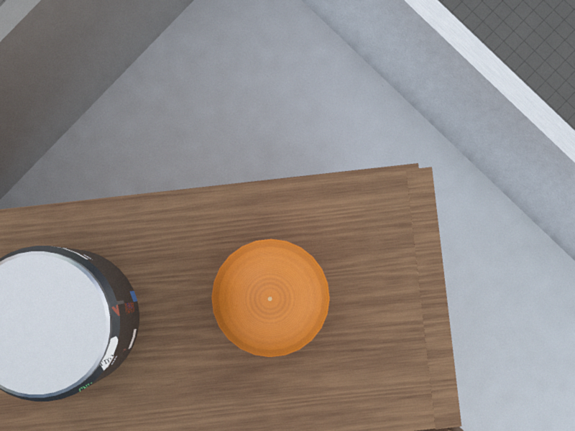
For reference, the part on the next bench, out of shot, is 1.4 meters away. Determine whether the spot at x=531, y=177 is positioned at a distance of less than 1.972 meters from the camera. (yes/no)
Yes.
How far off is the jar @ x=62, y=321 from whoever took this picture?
0.873 meters.
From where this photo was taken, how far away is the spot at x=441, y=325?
1.017 meters.
